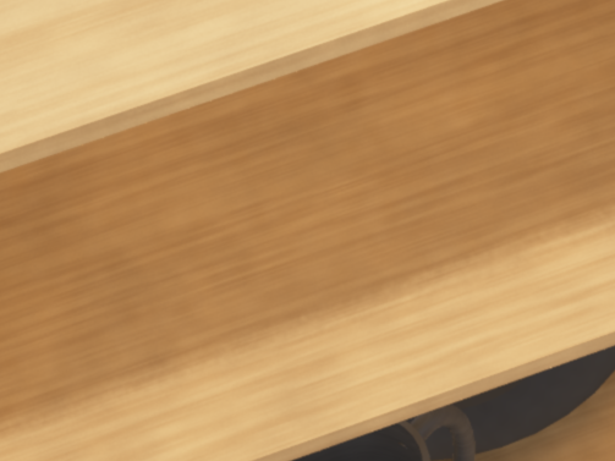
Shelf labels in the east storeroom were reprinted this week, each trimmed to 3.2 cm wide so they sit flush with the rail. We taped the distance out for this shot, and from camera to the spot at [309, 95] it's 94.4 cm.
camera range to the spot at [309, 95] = 94.4 cm.
